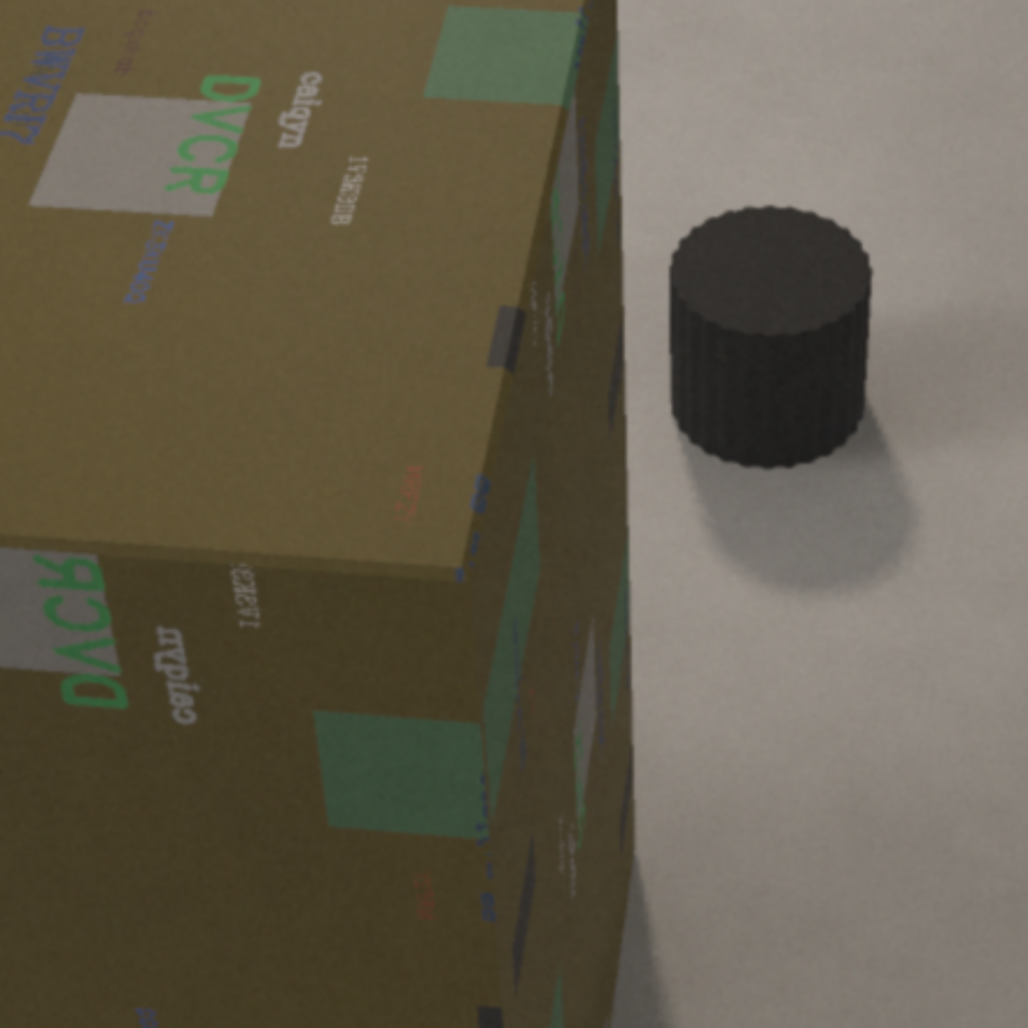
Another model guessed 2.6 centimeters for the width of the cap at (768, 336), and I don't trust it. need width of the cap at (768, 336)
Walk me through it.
Distance: about 46.5 cm
Opposite edges: (670, 338), (868, 338)
Apparent span = 868 - 670 = 198 px
Focal length: about 2810 px
True span = distance * apparent span / focal length = 46.5 * 198 / 2810 = 3.3 cm
